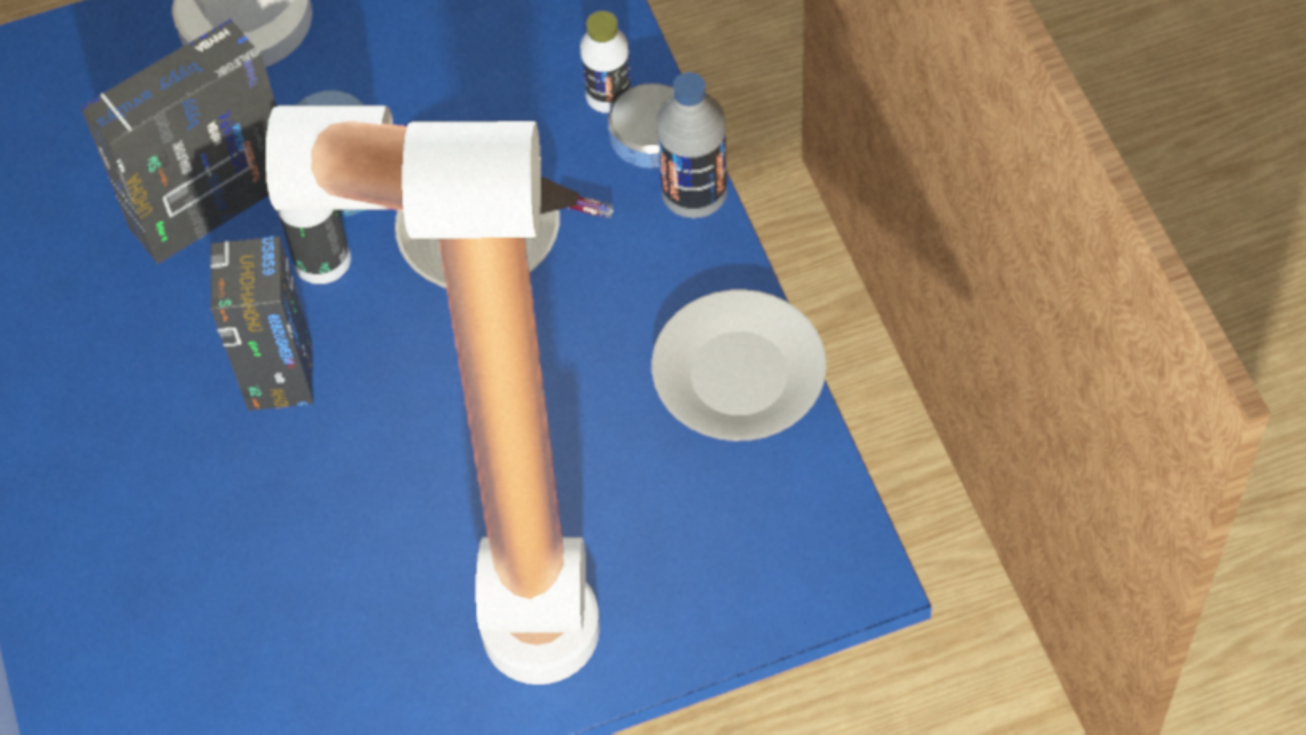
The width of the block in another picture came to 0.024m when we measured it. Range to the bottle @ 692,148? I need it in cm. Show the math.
Physical size ≈ 6.2 cm
Endpoints: (658, 146), (723, 143)
Size in pixels = √((723 − 658)² + (146 − 143)²) = 65 px
Focal length ≈ 2430 px
Distance = focal length × physical size / size in pixels = 2430 × 6.2 / 65 = 231.8 cm
